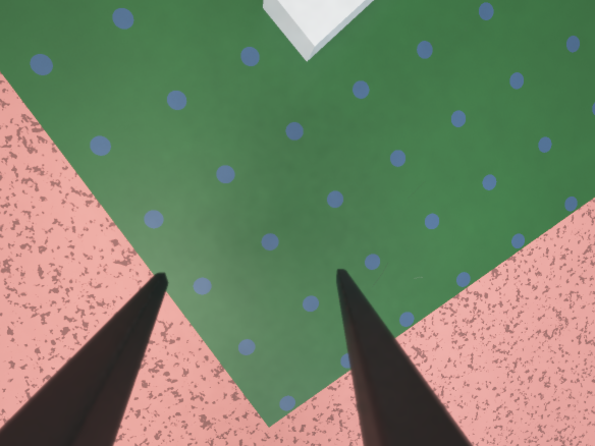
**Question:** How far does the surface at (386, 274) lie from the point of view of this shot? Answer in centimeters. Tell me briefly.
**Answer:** 19.2 cm or so.

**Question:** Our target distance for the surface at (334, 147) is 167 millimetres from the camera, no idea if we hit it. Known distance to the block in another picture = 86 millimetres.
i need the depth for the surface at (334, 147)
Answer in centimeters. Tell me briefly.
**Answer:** Its depth is about 17.6 cm.

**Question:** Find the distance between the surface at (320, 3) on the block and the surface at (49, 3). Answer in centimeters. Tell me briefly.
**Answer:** That's roughly 13.2 cm.

